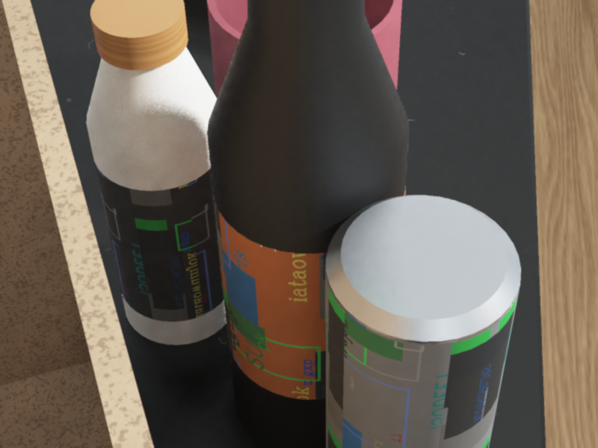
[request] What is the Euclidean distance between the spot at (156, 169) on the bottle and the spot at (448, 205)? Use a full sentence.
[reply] A straight line from the spot at (156, 169) on the bottle to the spot at (448, 205) would be 11.2 cm long.
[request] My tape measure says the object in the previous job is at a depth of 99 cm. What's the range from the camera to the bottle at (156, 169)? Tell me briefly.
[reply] The bottle at (156, 169) is at a depth of 38.4 cm.
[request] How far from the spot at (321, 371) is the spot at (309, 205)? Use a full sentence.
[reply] In the real scene, the spot at (309, 205) and the spot at (321, 371) are separated by 7.9 cm, point to point.
